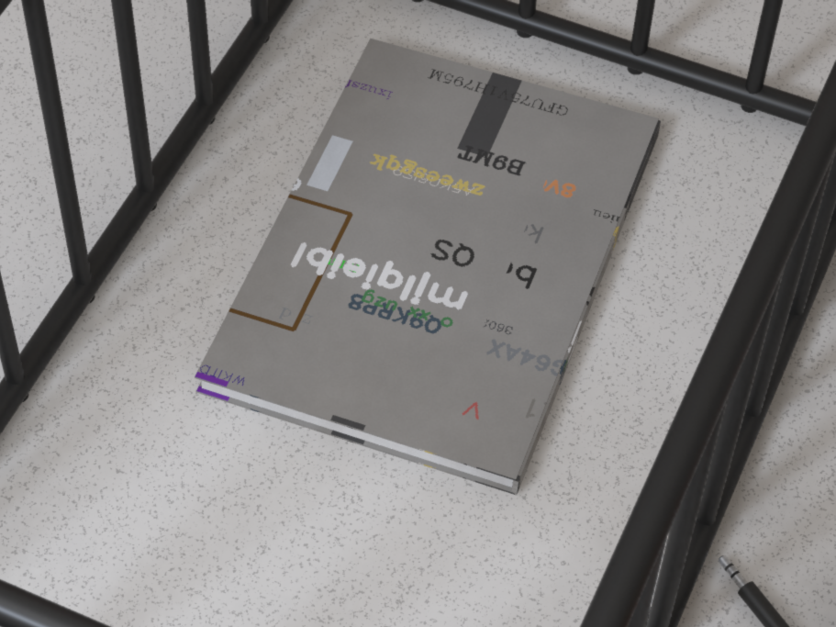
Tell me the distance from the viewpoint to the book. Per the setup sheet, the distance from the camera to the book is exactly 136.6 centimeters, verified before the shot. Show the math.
Distance = 136.6 cm, as given
Answer: 136.6 cm
